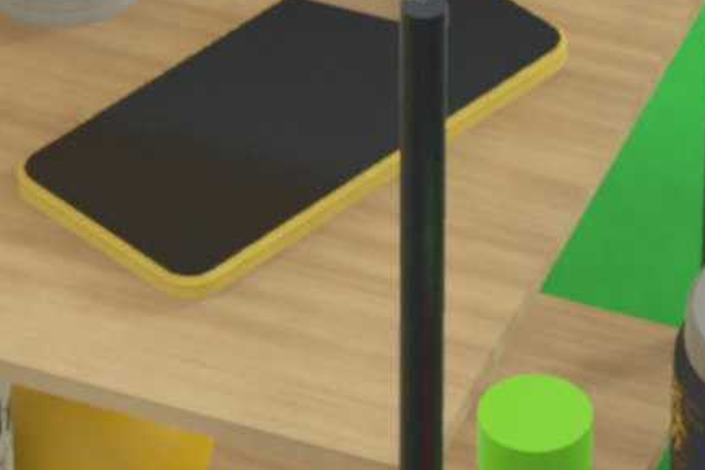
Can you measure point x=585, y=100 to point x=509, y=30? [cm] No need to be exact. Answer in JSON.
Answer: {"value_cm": 3}
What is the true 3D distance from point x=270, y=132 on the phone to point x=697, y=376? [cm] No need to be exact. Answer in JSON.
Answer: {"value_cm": 16}
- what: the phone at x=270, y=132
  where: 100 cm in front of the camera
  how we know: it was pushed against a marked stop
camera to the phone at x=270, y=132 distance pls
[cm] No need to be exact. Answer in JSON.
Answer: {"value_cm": 100}
